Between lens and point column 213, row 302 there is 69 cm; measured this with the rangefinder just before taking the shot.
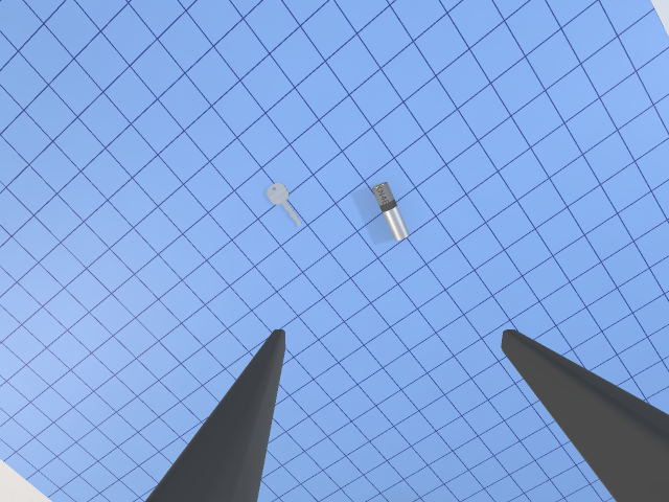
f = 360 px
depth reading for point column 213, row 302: 69 cm
